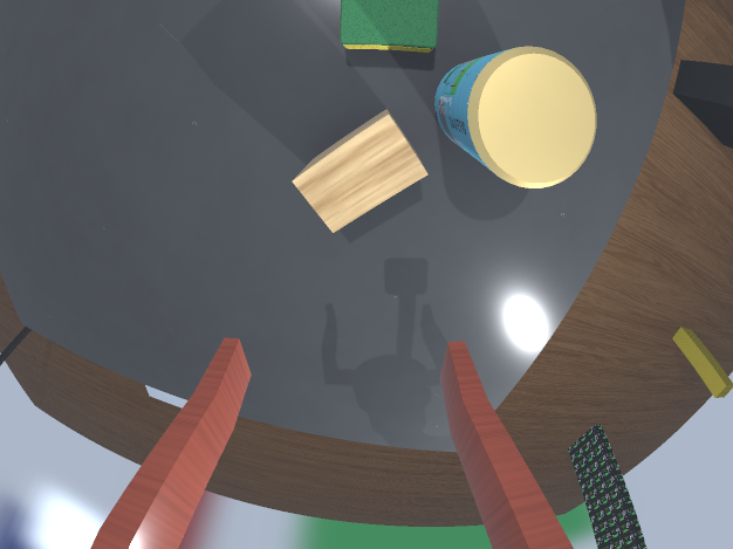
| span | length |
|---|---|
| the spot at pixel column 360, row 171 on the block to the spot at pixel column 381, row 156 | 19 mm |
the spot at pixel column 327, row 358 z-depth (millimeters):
447
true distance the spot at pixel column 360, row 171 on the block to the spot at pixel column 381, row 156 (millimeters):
19
